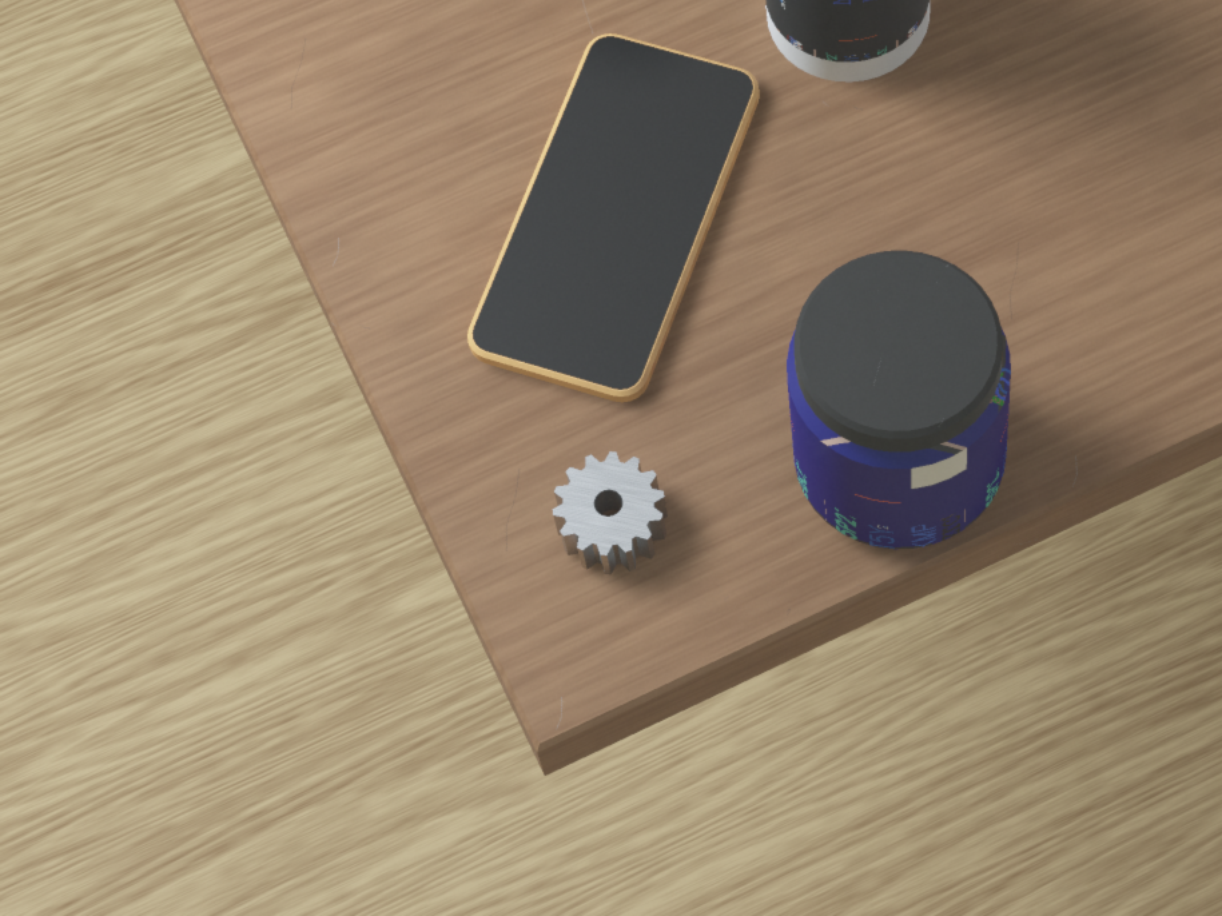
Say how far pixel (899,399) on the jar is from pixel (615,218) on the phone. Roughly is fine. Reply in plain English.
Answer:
From pixel (899,399) on the jar to pixel (615,218) on the phone it is 18 centimetres.
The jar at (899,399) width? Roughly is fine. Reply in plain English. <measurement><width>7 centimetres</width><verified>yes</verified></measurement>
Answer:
The jar at (899,399) measures 7 centimetres across.
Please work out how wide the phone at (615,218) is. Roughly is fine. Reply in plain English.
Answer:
The phone at (615,218) has a width of 7 centimetres.
